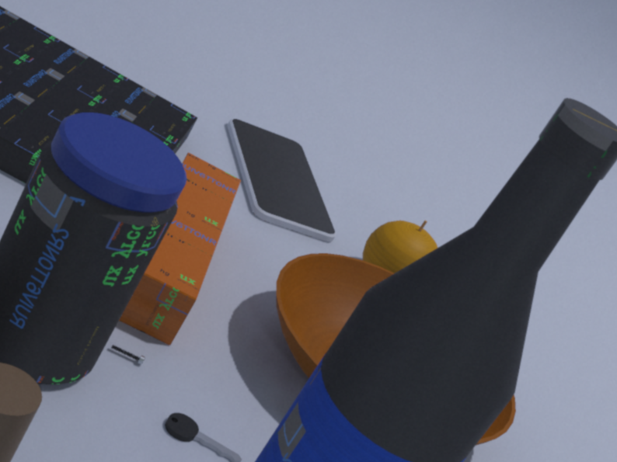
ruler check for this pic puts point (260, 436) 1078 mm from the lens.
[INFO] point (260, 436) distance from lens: 1078 mm
